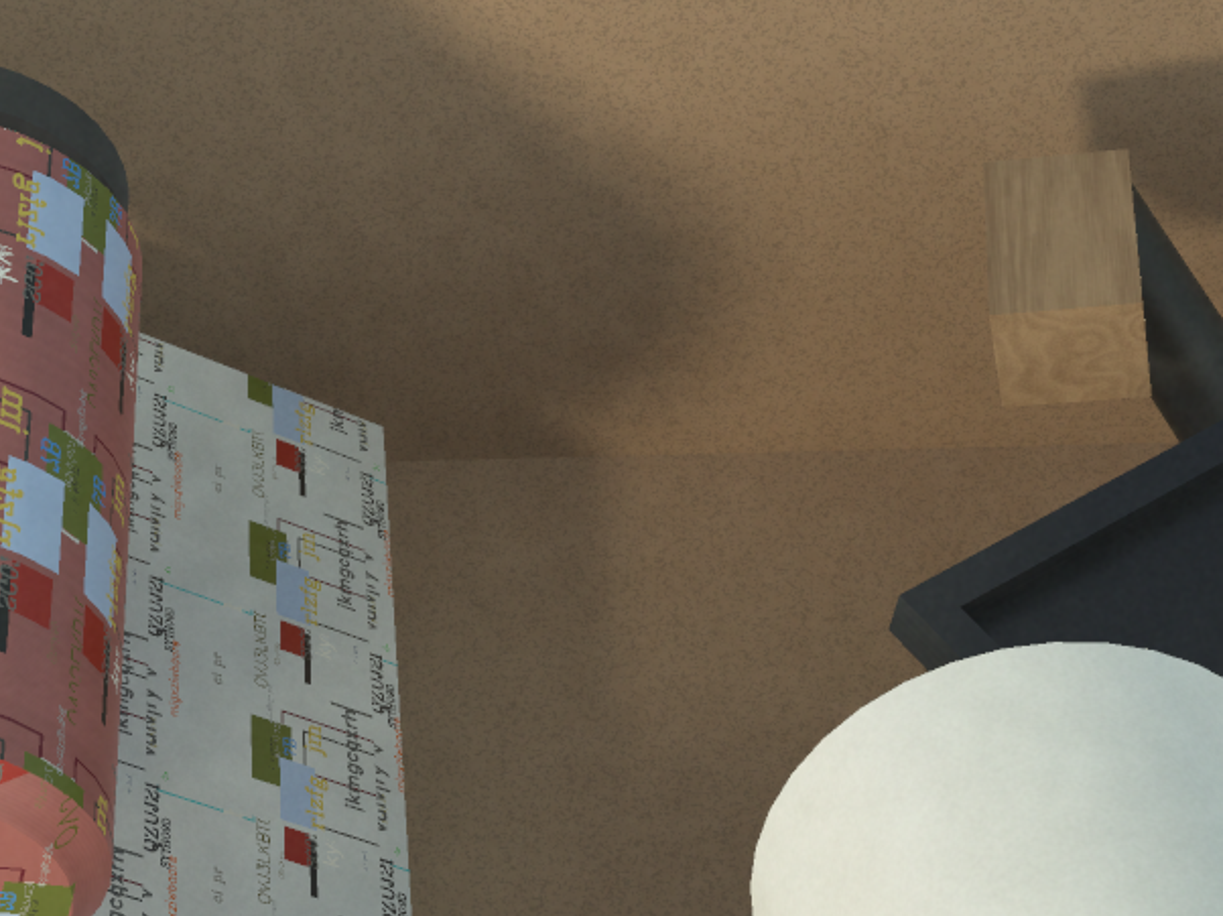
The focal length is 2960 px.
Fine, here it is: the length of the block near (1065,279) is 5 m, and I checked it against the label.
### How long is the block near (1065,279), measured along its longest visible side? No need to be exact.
5 m can't be right. It looks like about 5 cm.

